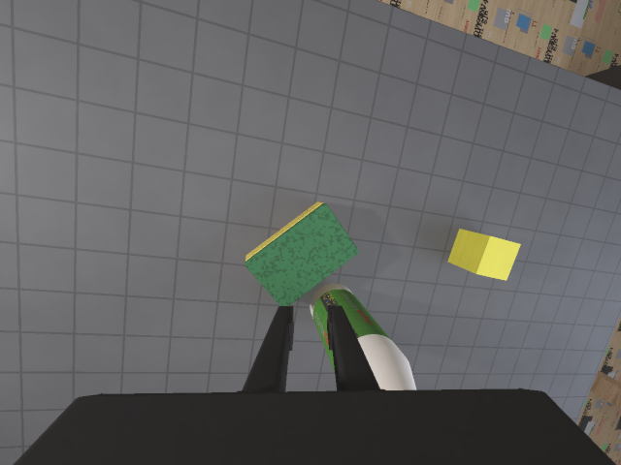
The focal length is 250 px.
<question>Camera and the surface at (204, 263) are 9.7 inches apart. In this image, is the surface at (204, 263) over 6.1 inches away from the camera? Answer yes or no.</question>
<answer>Yes.</answer>
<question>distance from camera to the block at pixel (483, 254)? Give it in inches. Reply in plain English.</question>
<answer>The camera is 10.2 inches from the block at pixel (483, 254).</answer>
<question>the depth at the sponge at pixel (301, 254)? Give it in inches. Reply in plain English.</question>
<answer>The camera is 9.3 inches from the sponge at pixel (301, 254).</answer>
